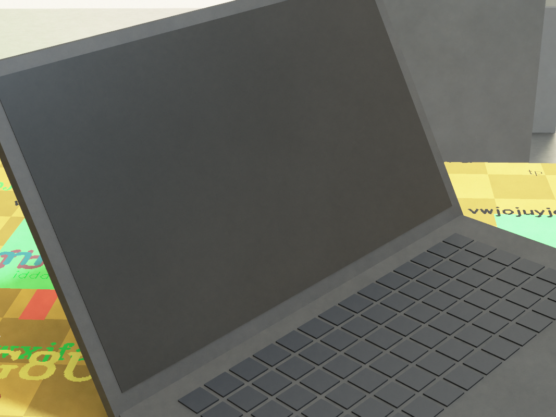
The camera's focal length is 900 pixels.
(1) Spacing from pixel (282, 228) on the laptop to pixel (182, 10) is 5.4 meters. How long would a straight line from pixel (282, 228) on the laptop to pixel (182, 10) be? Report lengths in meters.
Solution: 5.4 meters
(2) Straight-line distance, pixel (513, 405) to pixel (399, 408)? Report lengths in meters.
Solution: 0.073 meters
